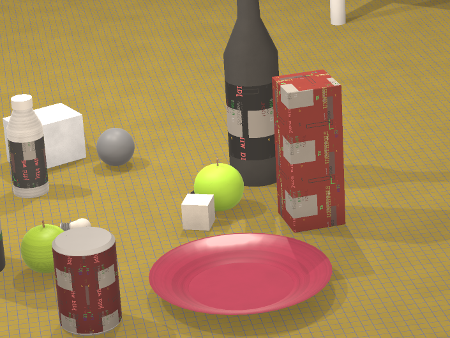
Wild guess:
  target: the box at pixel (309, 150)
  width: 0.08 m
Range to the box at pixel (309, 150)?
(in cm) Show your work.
Real size ≈ 9.3 cm
Endpoints: (275, 152), (342, 149)
Size in pixels = √((342 - 275)² + (152 - 149)²) = 67 px
Focal length ≈ 1540 px
Depth = focal length · real size / size in pixels = 1540 · 9.3 / 67 = 213.8 cm
